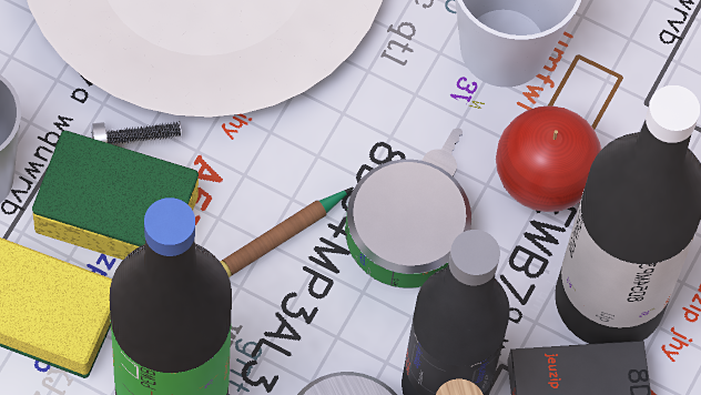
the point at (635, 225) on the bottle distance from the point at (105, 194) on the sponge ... 0.38 m
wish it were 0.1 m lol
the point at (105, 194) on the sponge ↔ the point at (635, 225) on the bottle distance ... 0.38 m
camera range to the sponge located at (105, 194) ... 2.07 m
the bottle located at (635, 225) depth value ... 1.91 m
